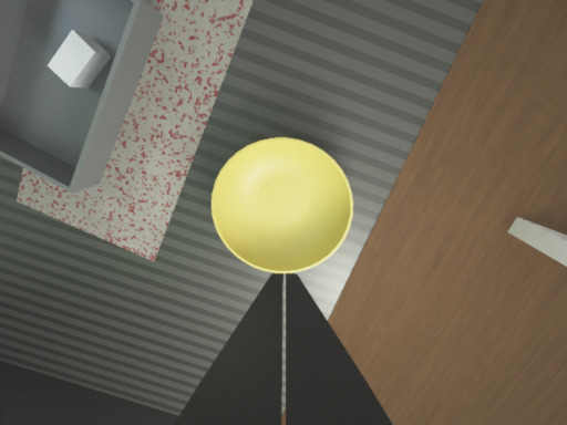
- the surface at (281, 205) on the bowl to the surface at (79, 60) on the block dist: 30 centimetres
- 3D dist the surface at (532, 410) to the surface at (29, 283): 191 centimetres
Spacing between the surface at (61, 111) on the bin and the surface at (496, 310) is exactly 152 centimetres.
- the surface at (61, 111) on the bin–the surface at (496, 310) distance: 152 centimetres
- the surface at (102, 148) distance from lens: 42 centimetres
